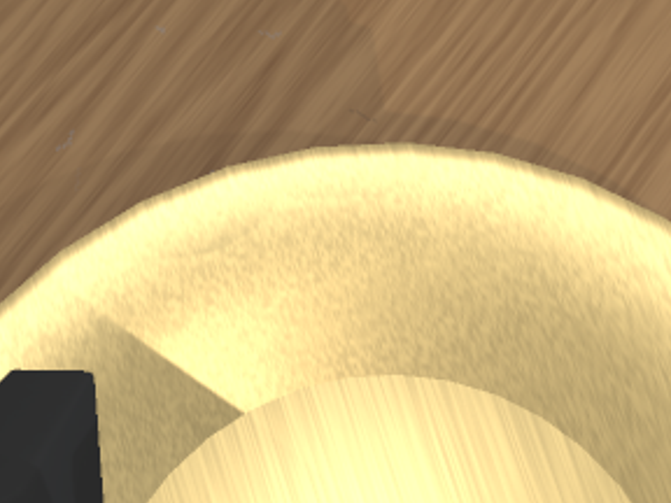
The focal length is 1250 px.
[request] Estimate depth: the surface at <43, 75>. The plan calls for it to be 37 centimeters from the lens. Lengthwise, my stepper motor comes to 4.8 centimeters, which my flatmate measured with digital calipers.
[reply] Maybe 26.8 centimeters.
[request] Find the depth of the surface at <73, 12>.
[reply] Roughly 27.1 centimeters from the viewpoint.
